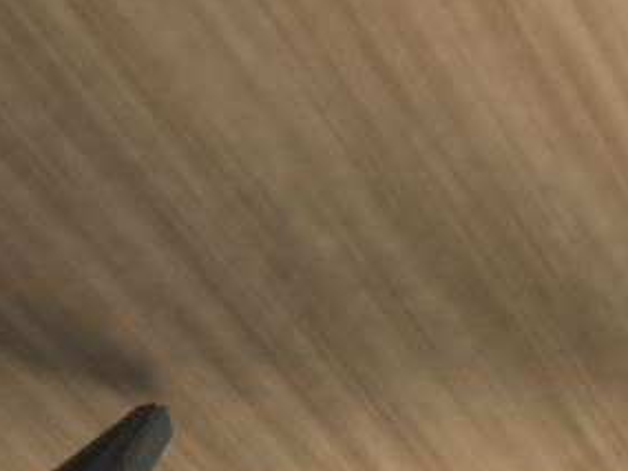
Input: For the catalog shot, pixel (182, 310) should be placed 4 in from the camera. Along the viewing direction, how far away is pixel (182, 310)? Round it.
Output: 5 in.
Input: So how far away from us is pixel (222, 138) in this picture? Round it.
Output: About 5 in from the camera.
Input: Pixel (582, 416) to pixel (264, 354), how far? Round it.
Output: Just about 2 in.
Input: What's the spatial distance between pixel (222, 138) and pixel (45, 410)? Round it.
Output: Roughly 3 in.
